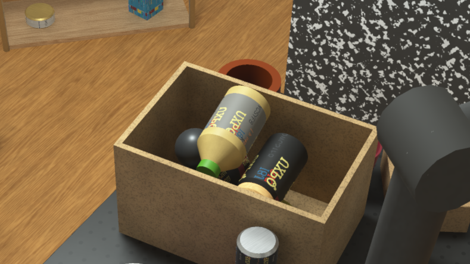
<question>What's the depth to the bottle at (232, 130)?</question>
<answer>1.33 metres</answer>
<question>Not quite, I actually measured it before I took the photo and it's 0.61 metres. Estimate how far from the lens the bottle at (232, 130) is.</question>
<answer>0.61 metres</answer>
